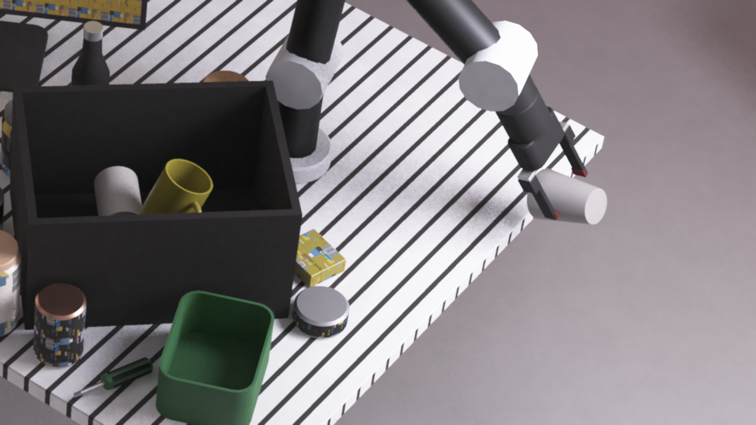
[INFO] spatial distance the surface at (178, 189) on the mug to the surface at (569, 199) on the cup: 0.6 m
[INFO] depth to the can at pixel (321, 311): 4 m
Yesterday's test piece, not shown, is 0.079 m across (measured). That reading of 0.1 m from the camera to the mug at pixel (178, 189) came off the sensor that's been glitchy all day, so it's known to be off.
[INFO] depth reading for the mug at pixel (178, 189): 3.9 m
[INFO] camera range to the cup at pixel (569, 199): 4.1 m
